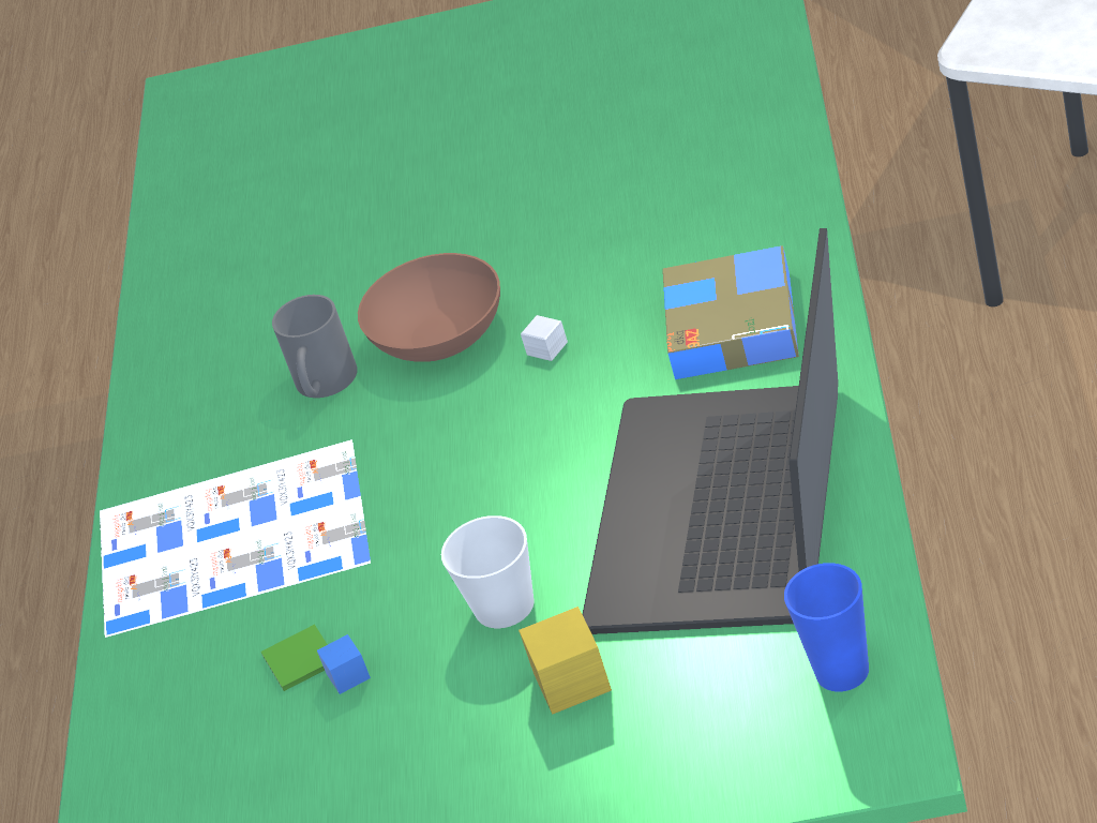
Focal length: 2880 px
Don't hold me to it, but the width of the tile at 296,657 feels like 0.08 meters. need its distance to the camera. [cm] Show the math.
Real size ≈ 6.2 cm
Edge pixels: (272, 671), (326, 644)
Size in pixels = √((326 - 272)² + (671 - 644)²) = 60 px
Distance = focal length × real size / size in pixels = 2880 × 6.2 / 60 = 297.6 cm
